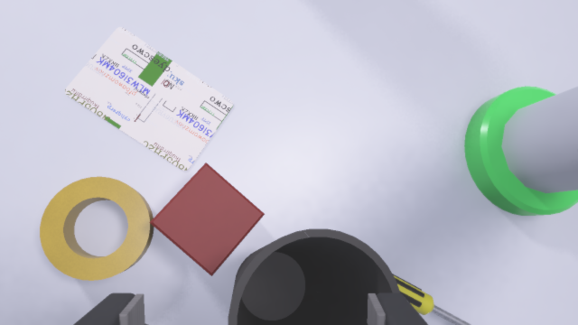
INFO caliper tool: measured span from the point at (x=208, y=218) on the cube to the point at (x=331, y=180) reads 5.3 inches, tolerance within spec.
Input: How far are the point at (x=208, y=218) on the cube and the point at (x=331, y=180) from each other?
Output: 5.3 inches.
